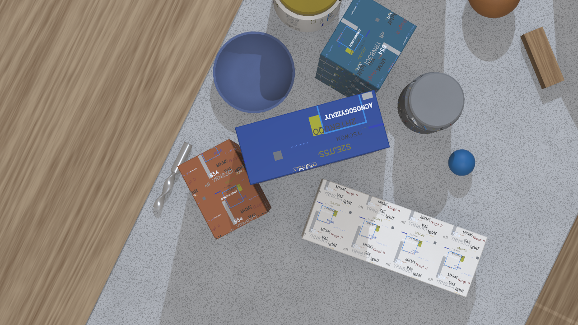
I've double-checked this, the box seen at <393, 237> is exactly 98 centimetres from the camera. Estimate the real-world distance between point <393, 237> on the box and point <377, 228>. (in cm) 2.2 centimetres
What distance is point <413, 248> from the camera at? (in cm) 98 centimetres
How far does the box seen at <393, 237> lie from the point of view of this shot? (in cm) 98 centimetres
